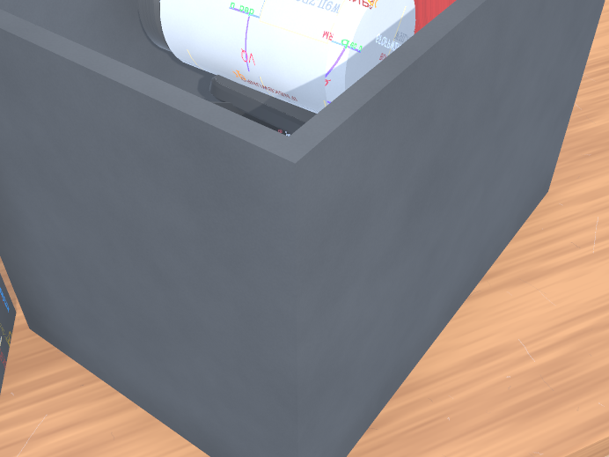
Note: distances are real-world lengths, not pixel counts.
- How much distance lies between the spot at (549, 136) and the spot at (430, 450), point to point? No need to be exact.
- About 21 centimeters.
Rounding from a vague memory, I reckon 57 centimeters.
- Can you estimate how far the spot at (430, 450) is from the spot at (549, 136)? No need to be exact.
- About 21 centimeters.
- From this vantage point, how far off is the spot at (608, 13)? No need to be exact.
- About 73 centimeters.
